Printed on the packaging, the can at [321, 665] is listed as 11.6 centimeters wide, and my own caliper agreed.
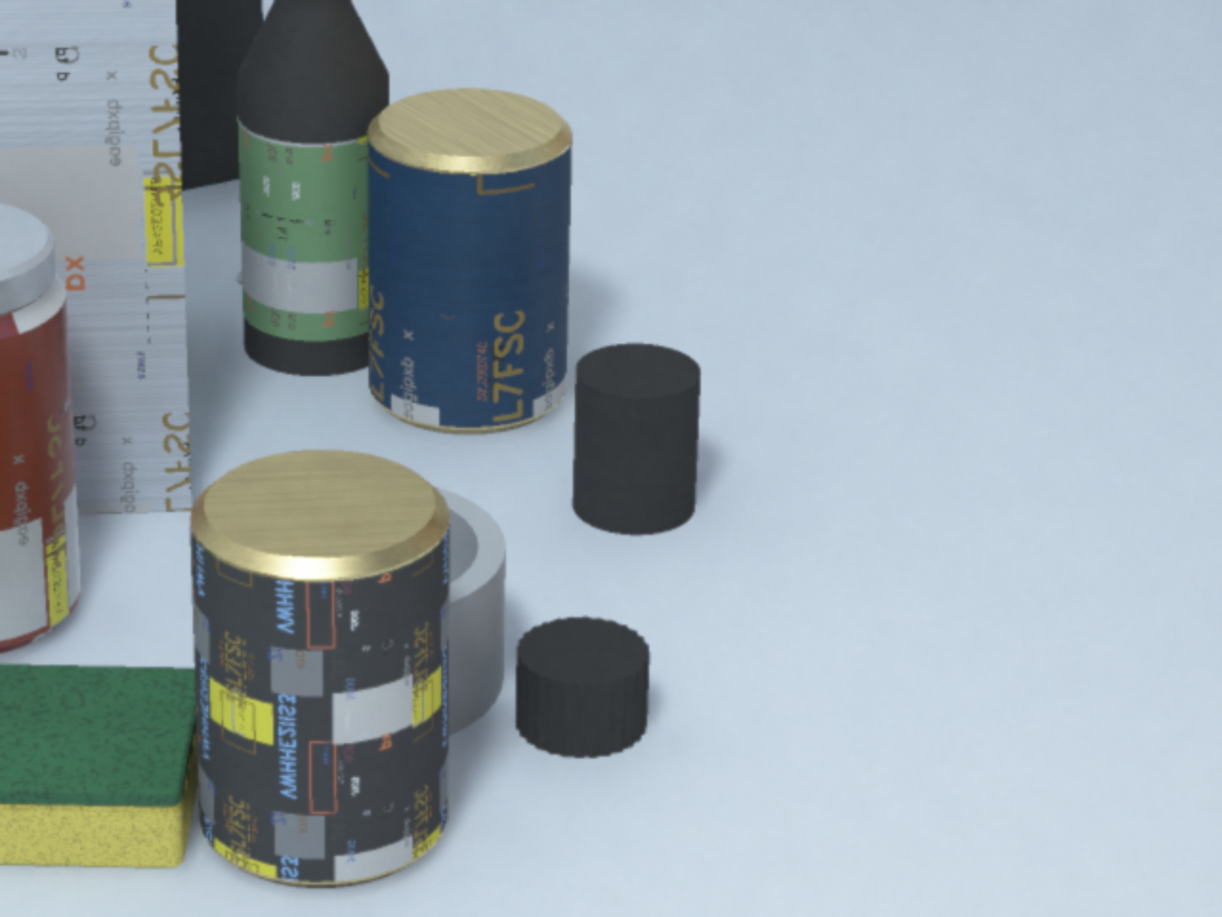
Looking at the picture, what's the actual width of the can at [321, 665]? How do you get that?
True size ≈ 11.6 cm (from the question)
So the width is 11.6 cm.
